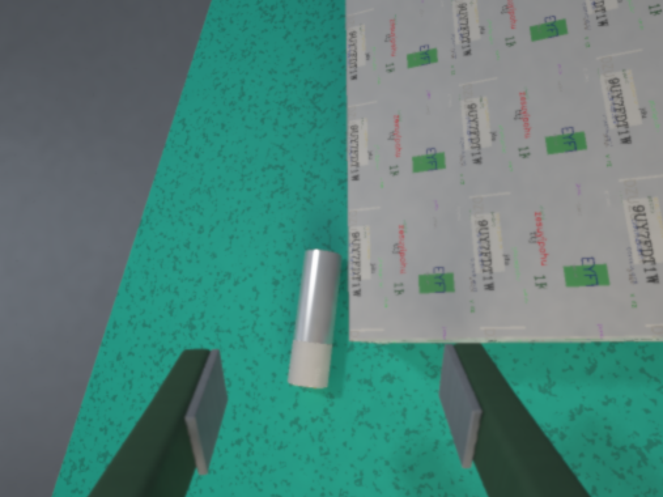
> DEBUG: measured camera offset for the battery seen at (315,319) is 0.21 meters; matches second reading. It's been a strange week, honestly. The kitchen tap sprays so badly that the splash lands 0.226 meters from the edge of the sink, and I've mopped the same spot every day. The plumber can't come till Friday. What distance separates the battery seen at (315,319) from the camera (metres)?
0.21 meters.
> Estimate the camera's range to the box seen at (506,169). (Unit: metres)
0.162 meters.
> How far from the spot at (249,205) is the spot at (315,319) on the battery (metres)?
0.095 meters.
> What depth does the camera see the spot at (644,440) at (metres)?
0.172 meters.
